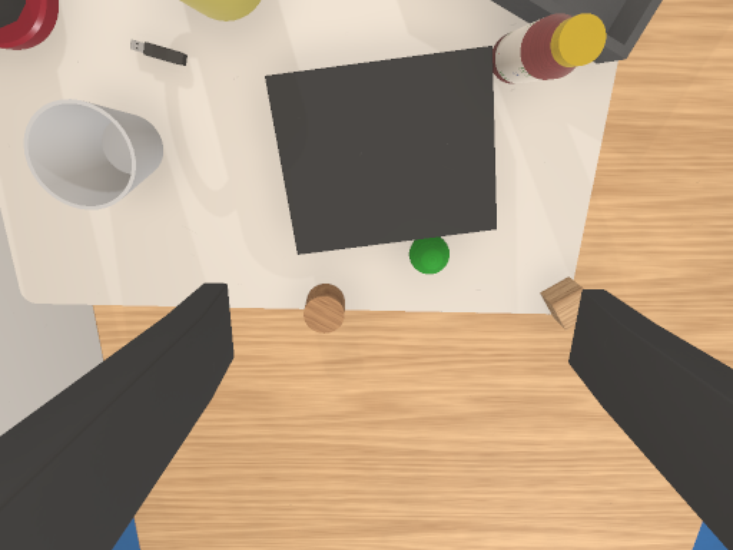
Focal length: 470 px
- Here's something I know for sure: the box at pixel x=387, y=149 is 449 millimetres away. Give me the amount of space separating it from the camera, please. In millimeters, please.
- It's 449 millimetres away.
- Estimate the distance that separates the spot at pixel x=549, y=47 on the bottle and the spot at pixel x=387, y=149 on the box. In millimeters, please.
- 160 millimetres
